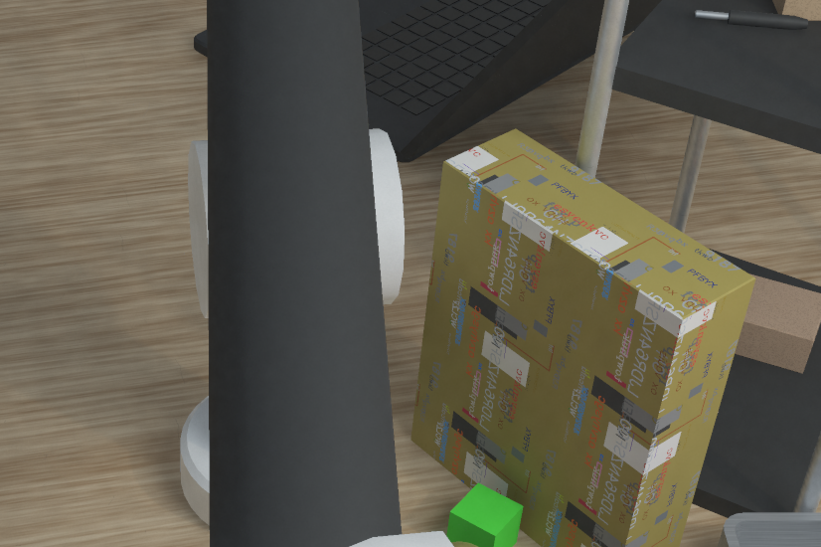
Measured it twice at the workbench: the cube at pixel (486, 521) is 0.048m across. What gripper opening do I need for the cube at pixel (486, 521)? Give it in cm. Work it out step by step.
Physical size ≈ 4.8 cm (from the question)
So the width is 4.8 cm.
